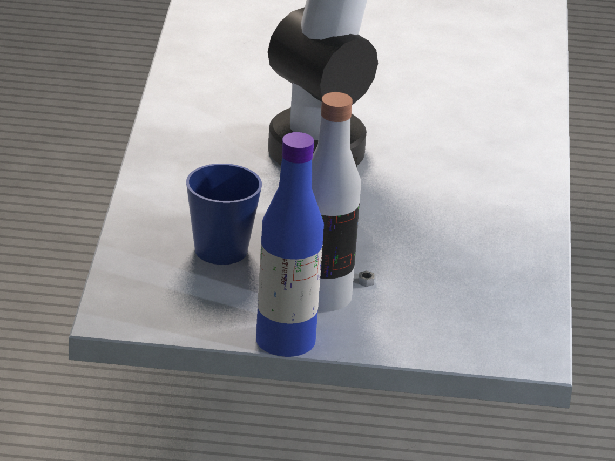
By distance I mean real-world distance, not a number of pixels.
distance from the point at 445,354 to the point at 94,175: 1.63 meters
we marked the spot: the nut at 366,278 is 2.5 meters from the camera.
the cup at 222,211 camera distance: 2.48 meters
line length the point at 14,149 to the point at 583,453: 1.16 meters
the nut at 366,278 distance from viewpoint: 2.5 meters
